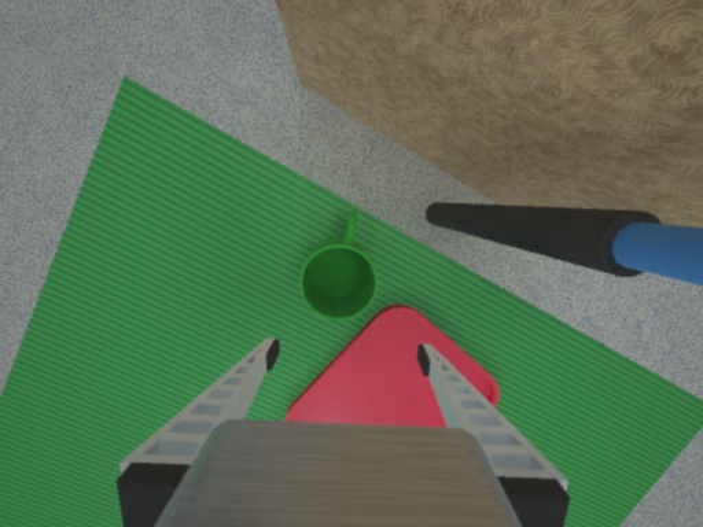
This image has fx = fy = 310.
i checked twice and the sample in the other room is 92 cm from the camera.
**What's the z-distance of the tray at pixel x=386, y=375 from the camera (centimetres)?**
Somewhere near 45.5 cm.

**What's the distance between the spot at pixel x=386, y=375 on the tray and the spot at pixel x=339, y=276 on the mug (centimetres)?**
They're about 16.3 cm apart.

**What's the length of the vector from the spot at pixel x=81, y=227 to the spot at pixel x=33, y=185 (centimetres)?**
About 111.6 cm, straight-line.

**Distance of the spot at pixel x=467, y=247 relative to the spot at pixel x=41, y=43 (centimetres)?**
~165 cm

